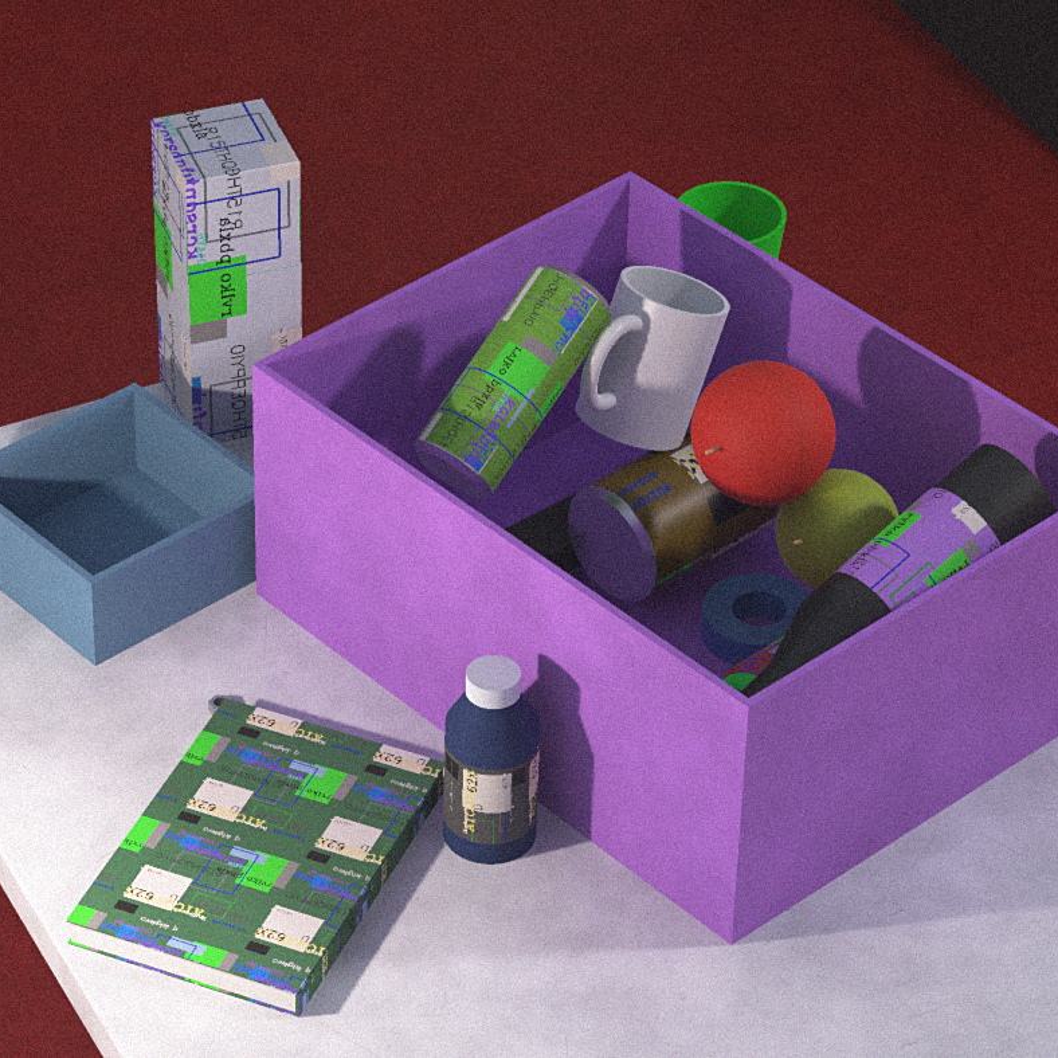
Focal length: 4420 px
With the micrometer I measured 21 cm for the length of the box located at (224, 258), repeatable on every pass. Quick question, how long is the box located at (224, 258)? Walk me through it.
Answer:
Physical size: about 21.0 cm, as given
There's nothing to calculate: the length is 21.0 cm.
